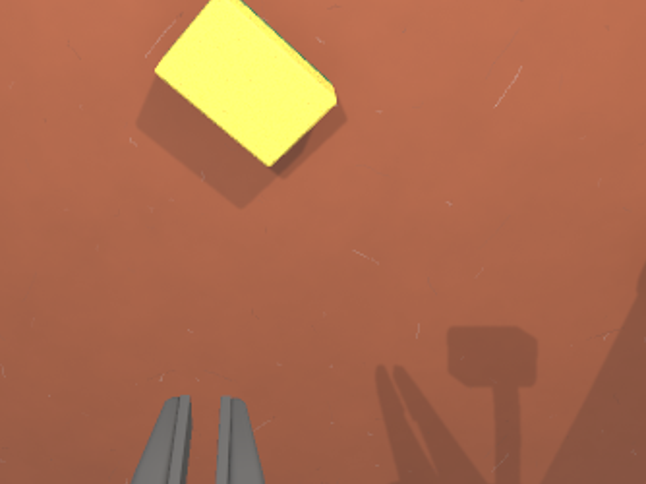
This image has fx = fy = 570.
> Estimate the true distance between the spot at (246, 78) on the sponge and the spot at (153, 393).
34.4 centimeters.
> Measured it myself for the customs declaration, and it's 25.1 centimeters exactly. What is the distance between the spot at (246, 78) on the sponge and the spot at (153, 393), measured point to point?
25.1 centimeters.
